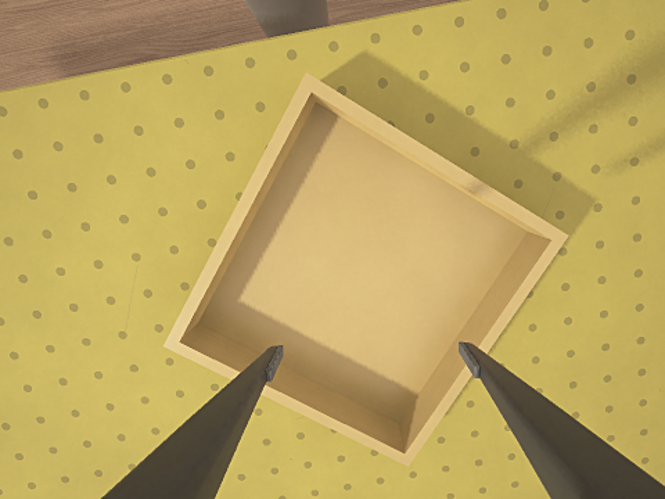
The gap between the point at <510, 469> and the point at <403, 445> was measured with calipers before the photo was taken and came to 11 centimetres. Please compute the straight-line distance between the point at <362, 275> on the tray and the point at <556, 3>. ~21.9 centimetres
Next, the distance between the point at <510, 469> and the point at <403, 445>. 11 centimetres
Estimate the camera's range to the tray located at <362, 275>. ~28 centimetres
